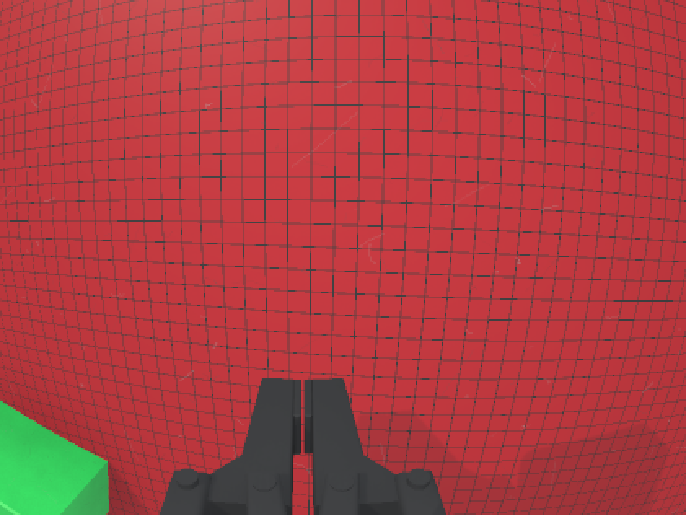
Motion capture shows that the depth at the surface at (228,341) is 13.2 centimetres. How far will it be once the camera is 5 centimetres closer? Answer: 8.2 centimetres
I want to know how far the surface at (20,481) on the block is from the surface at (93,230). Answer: 10.6 centimetres
